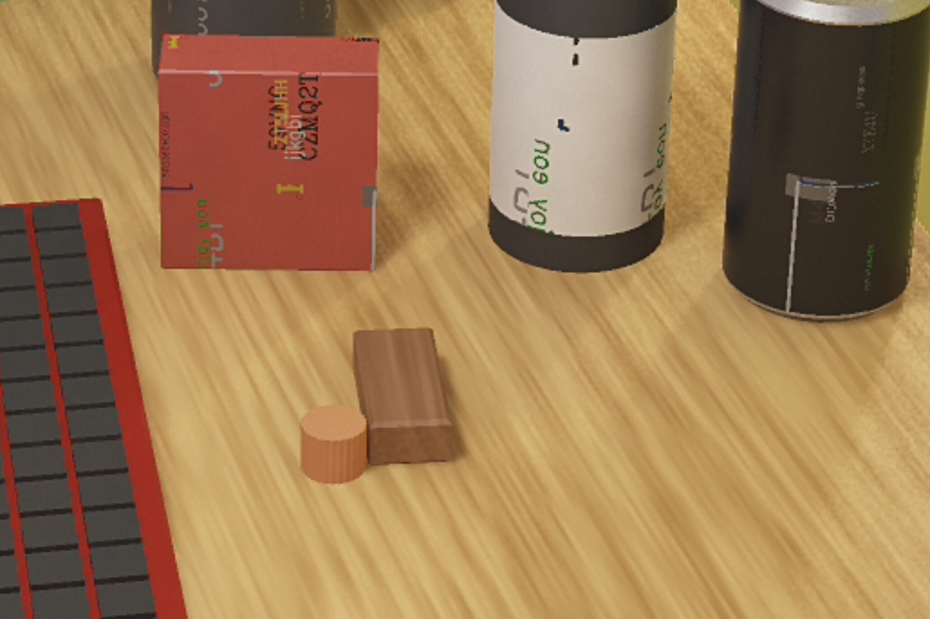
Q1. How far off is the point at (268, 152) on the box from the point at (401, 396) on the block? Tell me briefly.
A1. Somewhere around 119 millimetres.

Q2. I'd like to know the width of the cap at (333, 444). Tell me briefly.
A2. Somewhere near 21 millimetres.

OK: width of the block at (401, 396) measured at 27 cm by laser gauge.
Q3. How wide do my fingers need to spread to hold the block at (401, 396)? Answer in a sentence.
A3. Roughly 27 millimetres. The 27 cm figure must have the wrong number or unit.

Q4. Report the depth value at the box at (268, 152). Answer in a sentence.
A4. I'd estimate 1216 millimetres.

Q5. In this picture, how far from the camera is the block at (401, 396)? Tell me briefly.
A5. 1139 millimetres from the camera.

